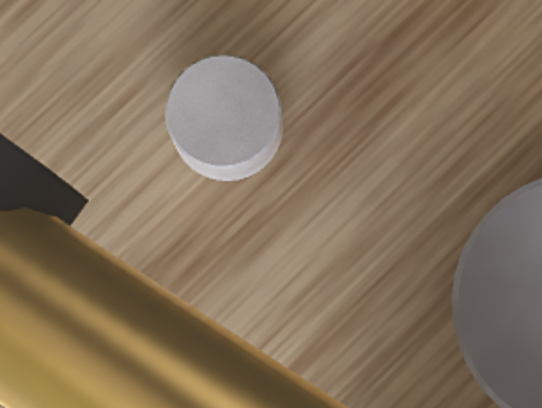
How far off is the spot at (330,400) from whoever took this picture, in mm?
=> Estimated at 555 mm.
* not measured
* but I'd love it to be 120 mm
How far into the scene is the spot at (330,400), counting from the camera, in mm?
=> Depth: 555 mm.
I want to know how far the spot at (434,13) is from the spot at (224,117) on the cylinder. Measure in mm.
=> Roughly 124 mm.
